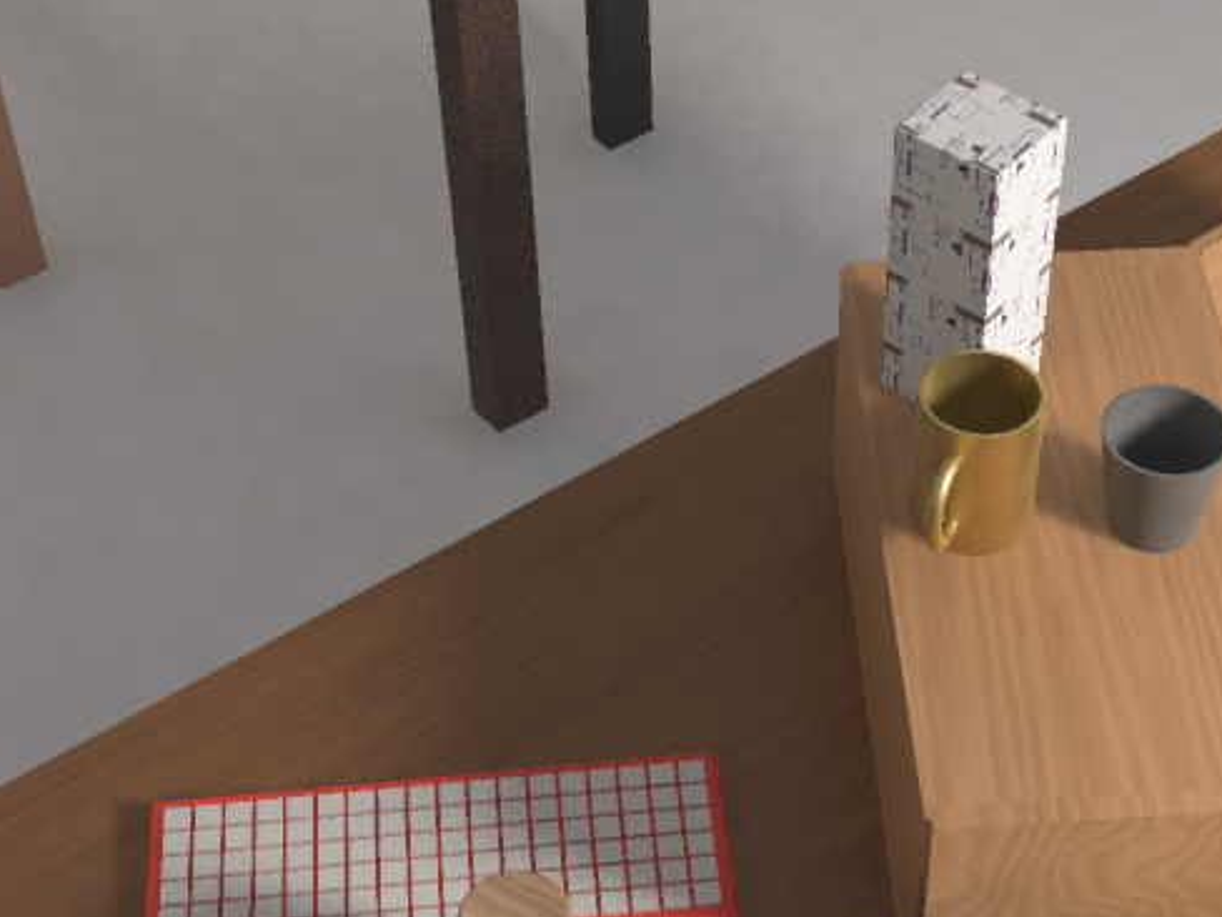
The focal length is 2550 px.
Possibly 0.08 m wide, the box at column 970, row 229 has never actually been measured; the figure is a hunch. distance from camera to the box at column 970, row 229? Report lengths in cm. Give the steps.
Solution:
True size: about 9.9 cm
Edges: (891, 232), (1053, 242)
Apparent size = sqrt((1053 - 891)^2 + (242 - 232)^2) = 162 px
Depth = focal length * true size / apparent size = 2550 * 9.9 / 162 = 155.8 cm
